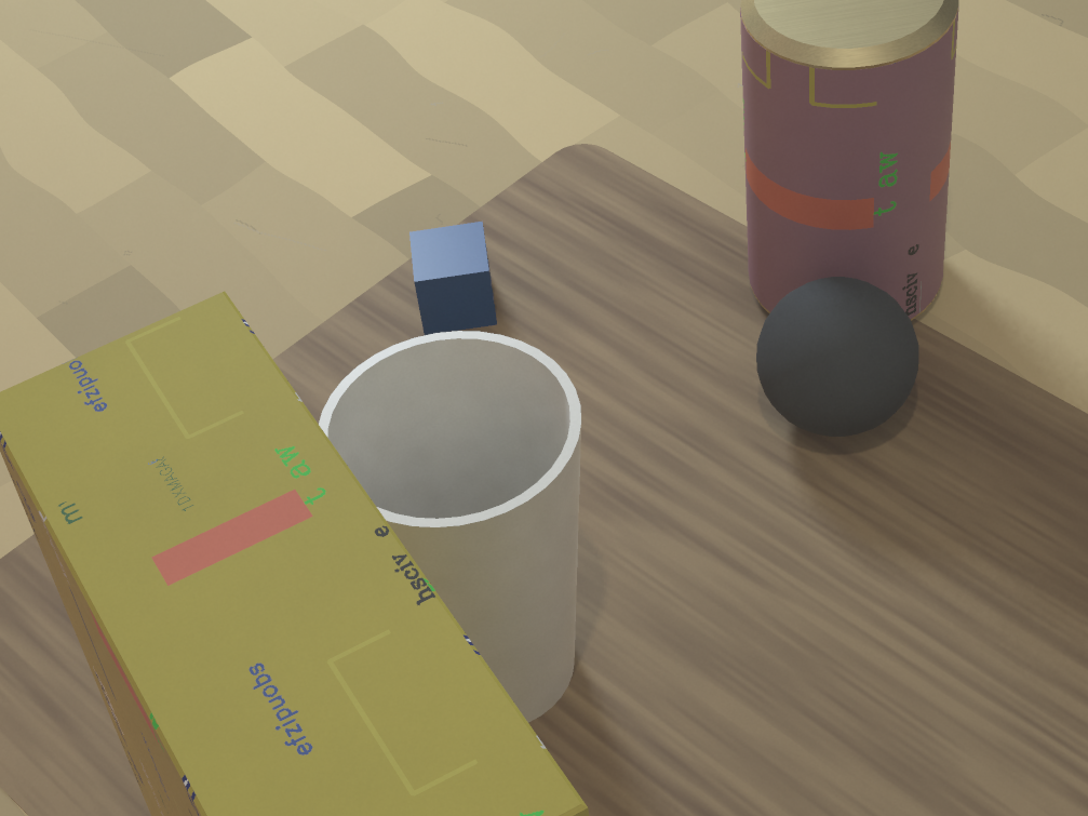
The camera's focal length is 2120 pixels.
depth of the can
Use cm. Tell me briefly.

The can is at a depth of 65.5 centimeters.

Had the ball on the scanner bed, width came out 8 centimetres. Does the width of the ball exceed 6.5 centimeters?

yep

